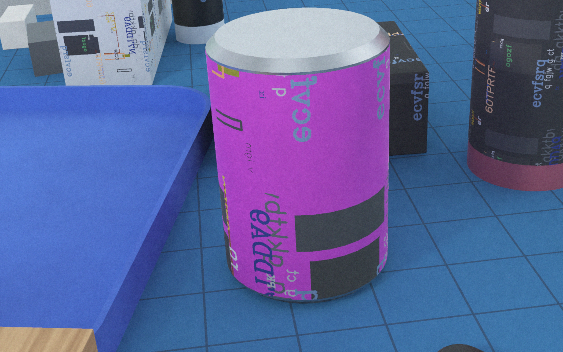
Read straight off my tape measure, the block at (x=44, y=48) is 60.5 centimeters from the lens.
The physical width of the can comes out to 7.1 centimeters.
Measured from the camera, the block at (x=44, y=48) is 60.5 centimeters away.
